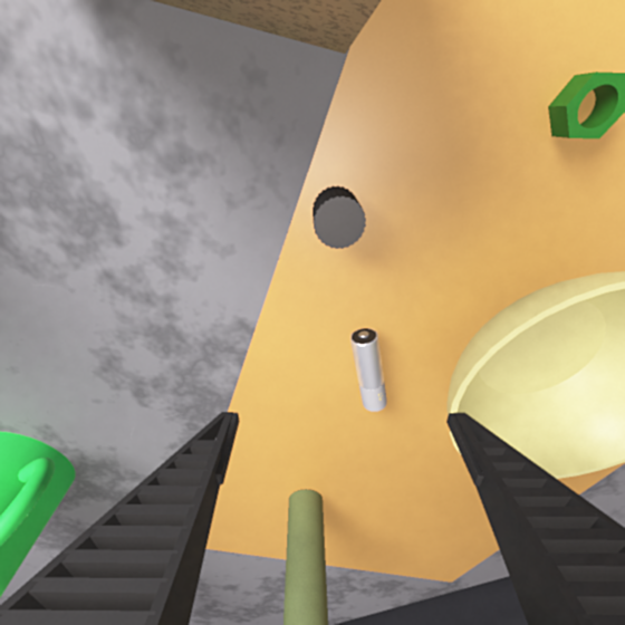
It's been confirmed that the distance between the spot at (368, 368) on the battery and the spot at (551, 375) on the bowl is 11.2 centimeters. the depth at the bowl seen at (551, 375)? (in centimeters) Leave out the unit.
18.6

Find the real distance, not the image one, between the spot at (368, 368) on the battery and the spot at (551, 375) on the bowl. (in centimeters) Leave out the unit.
11.2

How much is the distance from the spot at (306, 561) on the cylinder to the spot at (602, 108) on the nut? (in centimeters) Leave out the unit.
27.8

